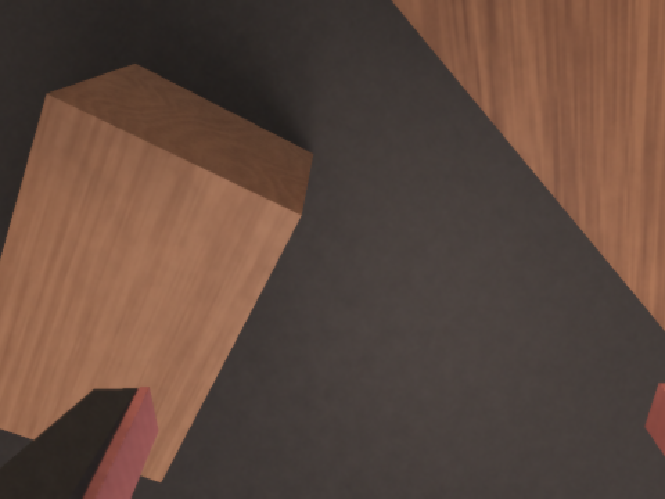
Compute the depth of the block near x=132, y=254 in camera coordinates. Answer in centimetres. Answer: 12.3 cm.
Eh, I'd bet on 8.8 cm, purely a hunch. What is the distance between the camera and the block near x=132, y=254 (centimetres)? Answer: 12.3 cm.
